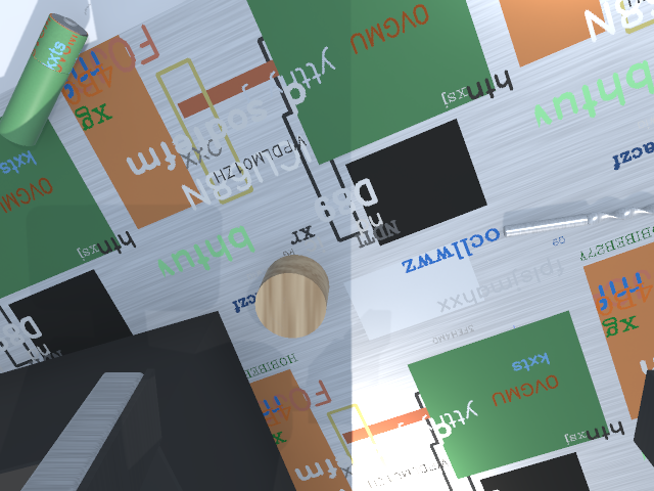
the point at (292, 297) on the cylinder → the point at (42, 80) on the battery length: 12.4cm
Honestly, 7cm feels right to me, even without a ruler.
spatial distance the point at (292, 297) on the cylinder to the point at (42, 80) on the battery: 12.4cm
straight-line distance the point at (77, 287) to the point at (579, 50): 22.7cm
